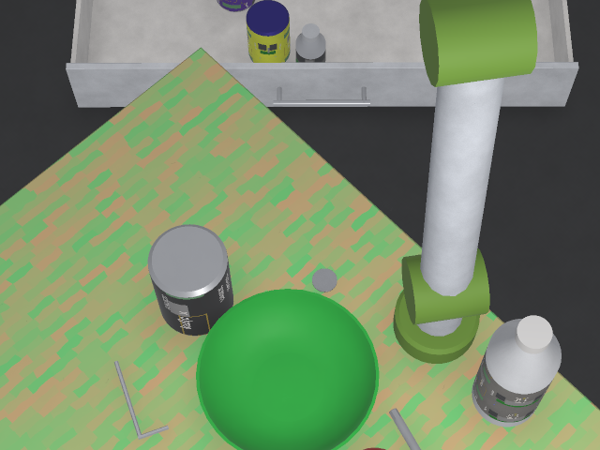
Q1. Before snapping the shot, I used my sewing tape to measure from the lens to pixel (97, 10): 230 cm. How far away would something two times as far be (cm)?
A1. 460 cm

